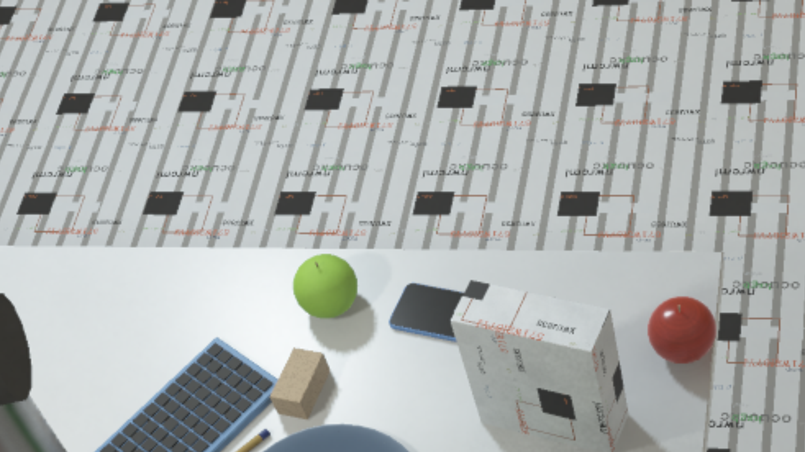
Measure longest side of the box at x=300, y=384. 0.09 m
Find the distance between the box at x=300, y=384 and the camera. 2.07 m
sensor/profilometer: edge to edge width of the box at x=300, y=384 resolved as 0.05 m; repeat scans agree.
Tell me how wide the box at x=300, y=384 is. 0.05 m
